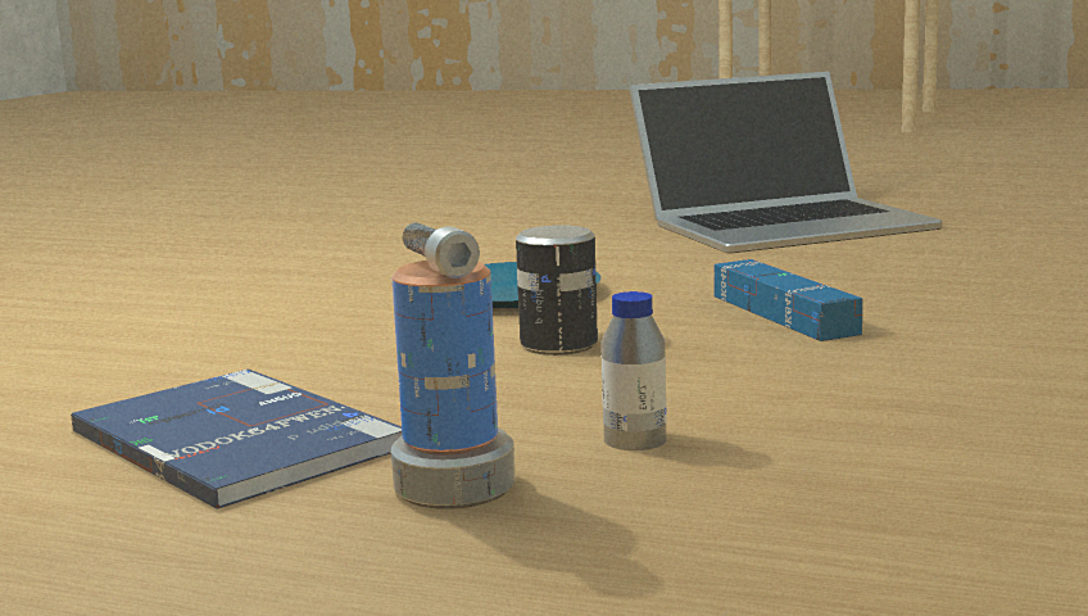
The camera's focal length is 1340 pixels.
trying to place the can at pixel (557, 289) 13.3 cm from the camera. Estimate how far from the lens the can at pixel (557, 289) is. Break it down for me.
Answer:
Physical size ≈ 7.1 cm
Endpoints: (518, 291), (595, 289)
Size in pixels = sqrt((595 - 518)^2 + (291 - 289)^2) = 77 px
Depth = focal length * physical size / size in pixels = 1340 * 7.1 / 77 = 123.6 cm
